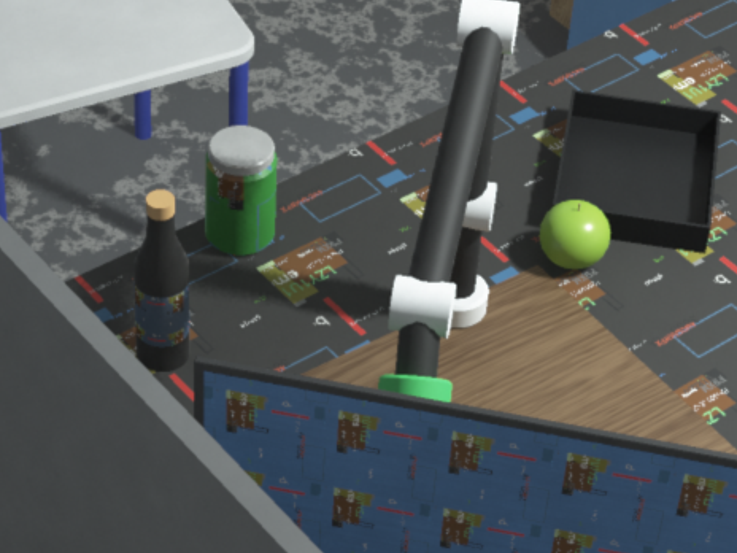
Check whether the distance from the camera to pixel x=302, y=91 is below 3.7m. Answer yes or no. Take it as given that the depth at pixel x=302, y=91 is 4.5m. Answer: no
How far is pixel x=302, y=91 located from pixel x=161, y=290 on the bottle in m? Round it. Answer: 1.8
